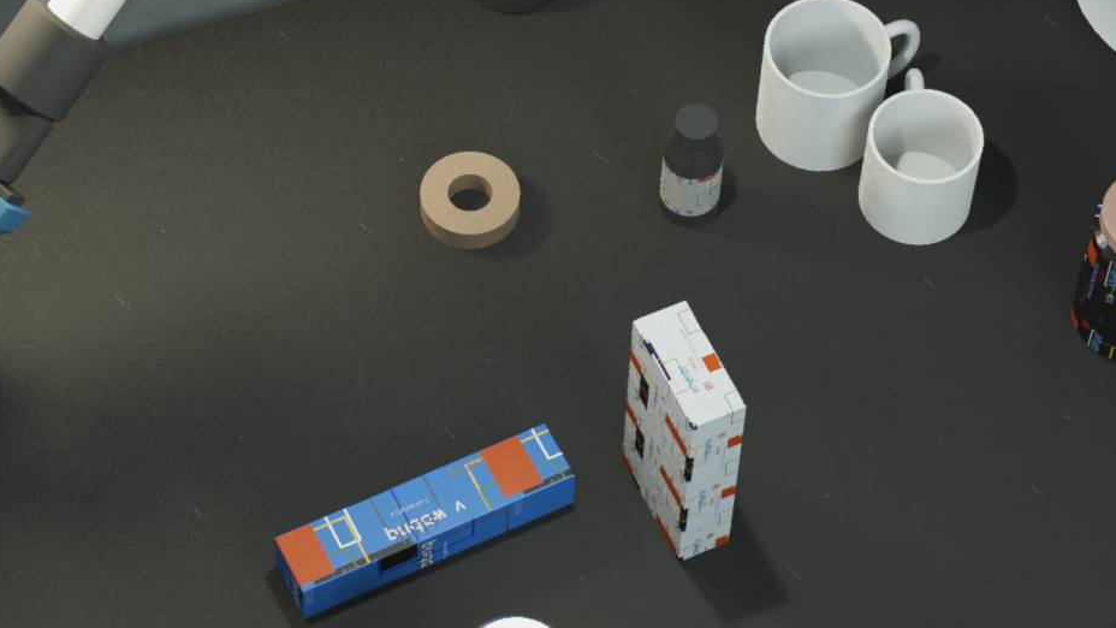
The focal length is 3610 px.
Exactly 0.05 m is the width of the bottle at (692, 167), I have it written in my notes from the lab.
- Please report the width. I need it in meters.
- 0.05 m.
